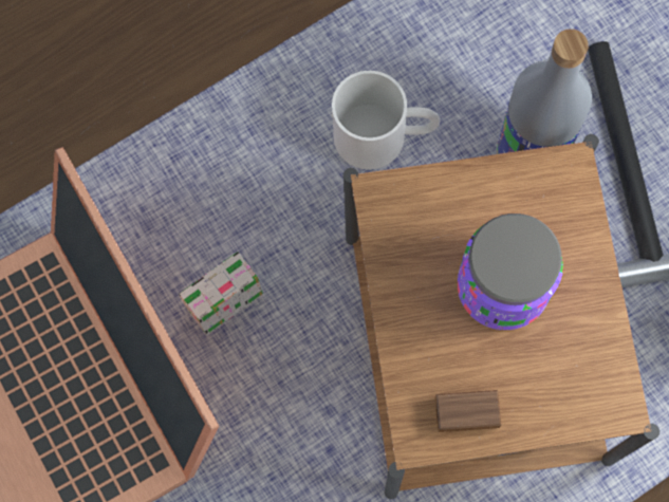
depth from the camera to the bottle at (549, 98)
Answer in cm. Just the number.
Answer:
119.5
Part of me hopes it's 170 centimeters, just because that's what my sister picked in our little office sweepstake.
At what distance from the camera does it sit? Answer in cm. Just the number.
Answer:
119.5
